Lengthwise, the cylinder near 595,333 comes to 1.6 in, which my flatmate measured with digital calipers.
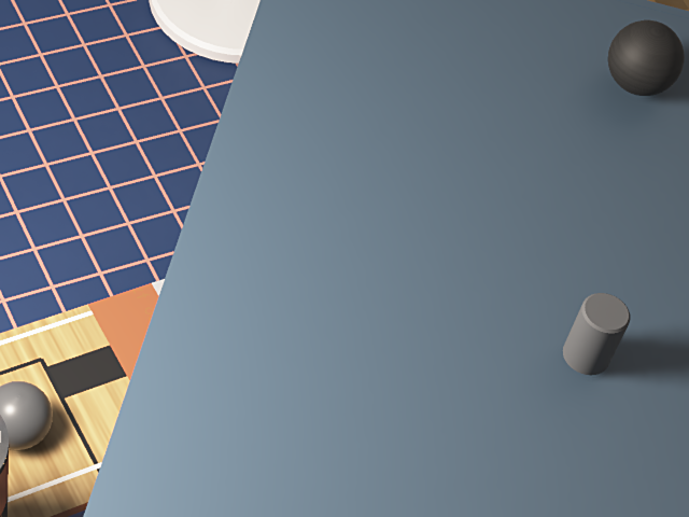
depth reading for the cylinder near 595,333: 31.2 in
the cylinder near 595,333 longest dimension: 1.6 in
